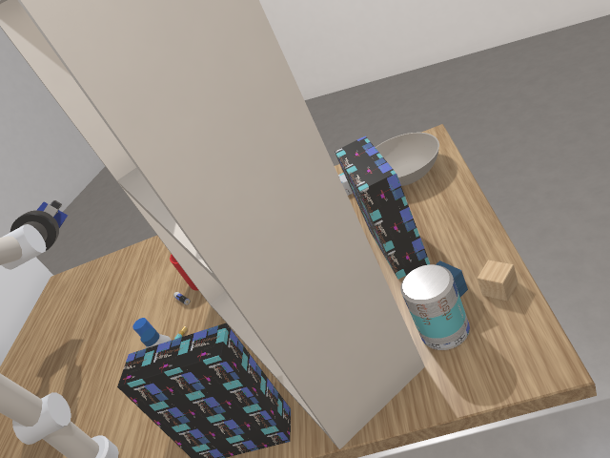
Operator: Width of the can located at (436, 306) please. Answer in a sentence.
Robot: It's about 69 mm across.
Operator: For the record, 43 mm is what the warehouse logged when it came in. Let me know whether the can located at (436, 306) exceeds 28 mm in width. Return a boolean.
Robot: True
